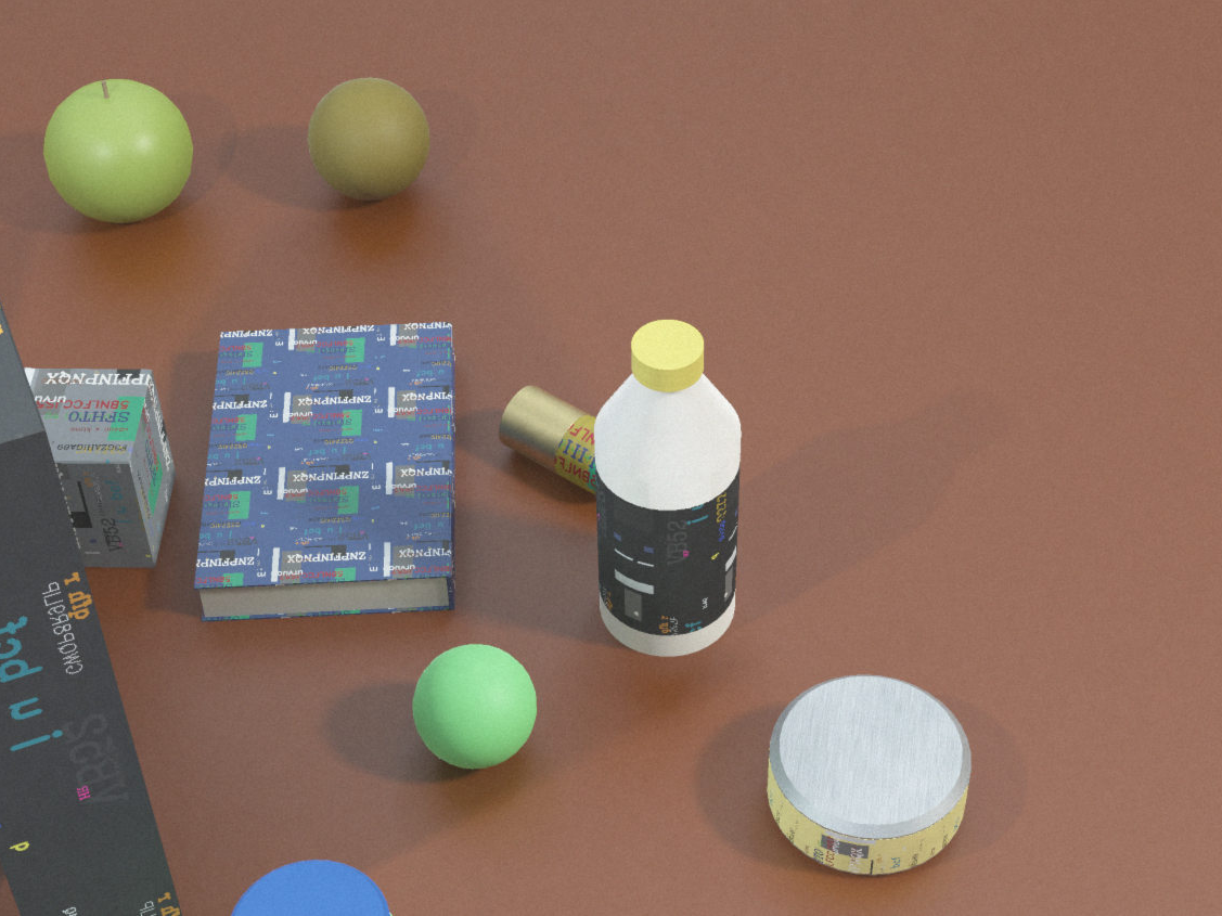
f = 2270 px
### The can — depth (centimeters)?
94.5 centimetres

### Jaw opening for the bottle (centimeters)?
6.2 centimetres

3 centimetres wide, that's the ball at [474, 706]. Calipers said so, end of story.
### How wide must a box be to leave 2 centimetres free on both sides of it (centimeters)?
7 centimetres

